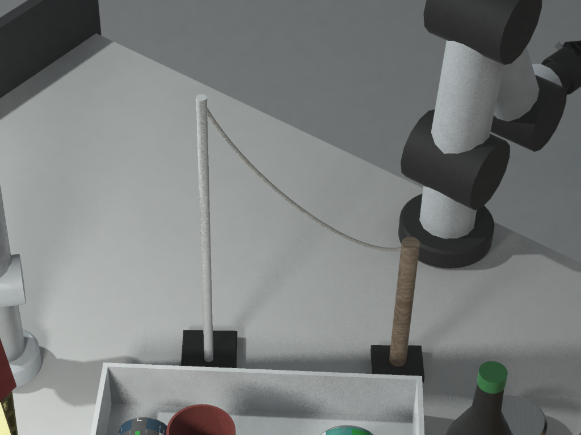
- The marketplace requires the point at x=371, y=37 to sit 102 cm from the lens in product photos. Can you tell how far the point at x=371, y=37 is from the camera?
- Around 384 cm
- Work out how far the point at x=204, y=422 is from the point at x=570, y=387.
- Around 50 cm
